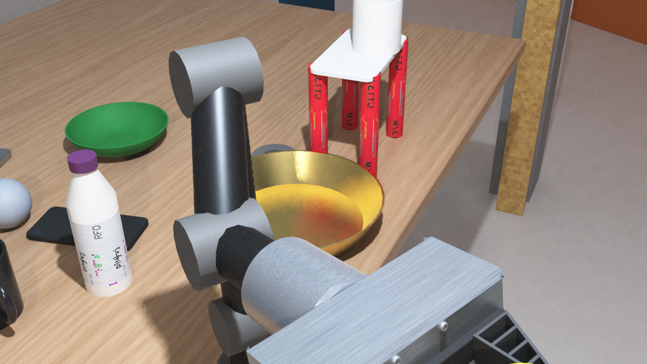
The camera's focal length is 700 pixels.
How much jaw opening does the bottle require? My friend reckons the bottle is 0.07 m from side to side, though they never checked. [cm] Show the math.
Distance from the camera: about 77.7 cm
Edges: (71, 227), (120, 217)
Size in the image = sqrt((120 - 71)^2 + (227 - 217)^2) = 50 px
Physical size = distance from the camera * size in the image / focal length = 77.7 * 50 / 700 = 5.5 cm
